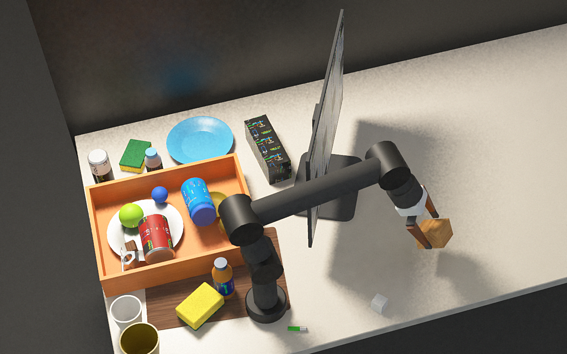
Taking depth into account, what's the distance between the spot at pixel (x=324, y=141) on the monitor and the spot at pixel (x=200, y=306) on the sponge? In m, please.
approx. 0.49 meters
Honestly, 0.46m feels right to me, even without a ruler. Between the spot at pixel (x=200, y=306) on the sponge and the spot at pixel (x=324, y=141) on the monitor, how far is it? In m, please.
approx. 0.49 meters
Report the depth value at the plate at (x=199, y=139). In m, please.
approx. 2.49 meters
